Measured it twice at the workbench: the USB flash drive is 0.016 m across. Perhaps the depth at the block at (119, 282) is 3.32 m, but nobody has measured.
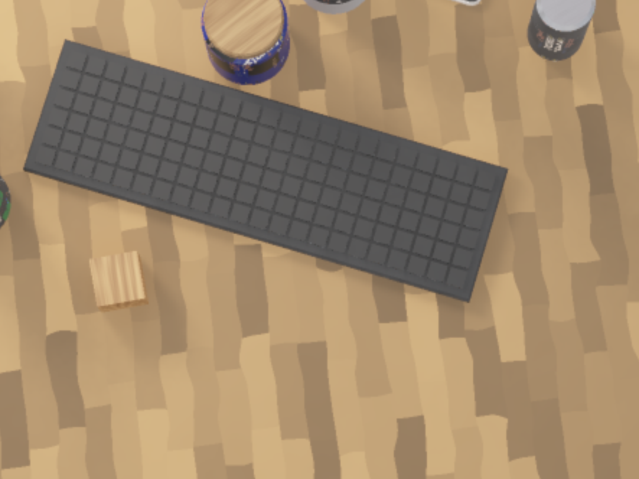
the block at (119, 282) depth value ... 2.45 m
